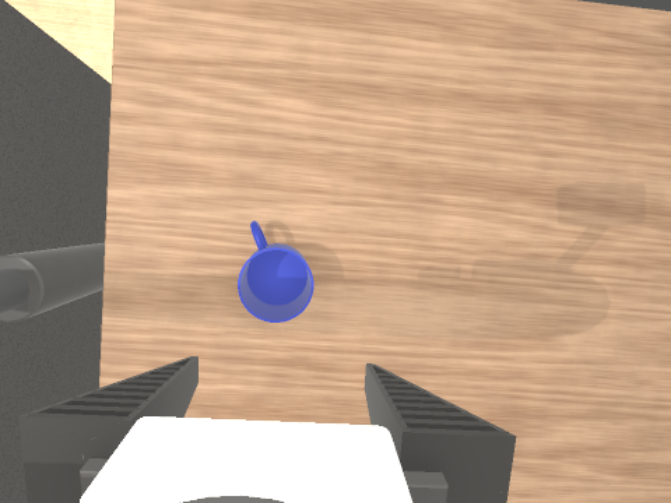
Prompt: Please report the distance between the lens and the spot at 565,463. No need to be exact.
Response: Approximately 62 cm.

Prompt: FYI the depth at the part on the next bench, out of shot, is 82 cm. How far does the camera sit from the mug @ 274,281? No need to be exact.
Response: Approximately 53 cm.

